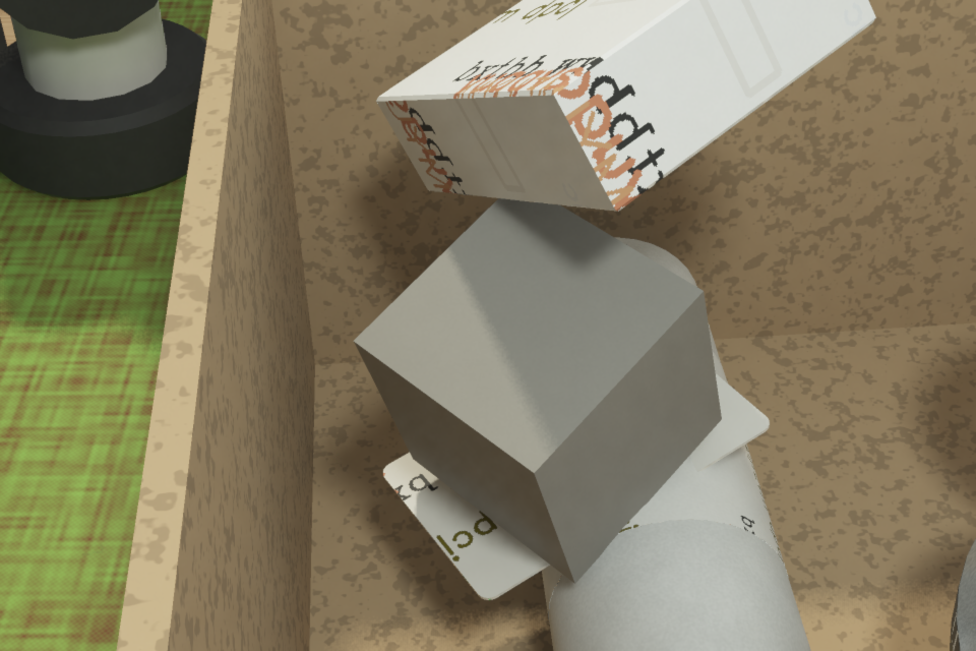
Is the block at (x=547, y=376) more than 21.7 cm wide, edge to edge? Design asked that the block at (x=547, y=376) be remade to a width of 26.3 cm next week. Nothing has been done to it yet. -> nope
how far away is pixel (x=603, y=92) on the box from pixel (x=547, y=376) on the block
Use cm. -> 6.3 cm
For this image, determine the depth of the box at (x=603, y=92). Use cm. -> 28.3 cm
